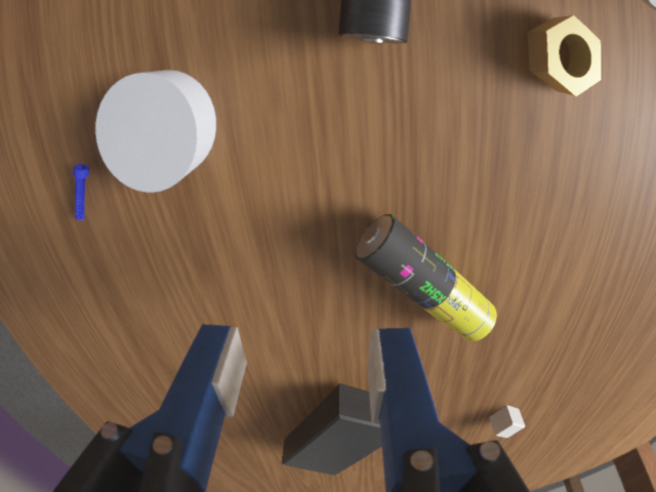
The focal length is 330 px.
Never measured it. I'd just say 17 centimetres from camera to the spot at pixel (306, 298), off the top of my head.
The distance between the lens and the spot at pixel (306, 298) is 15 centimetres.
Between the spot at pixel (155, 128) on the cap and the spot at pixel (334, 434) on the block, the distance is 18 centimetres.
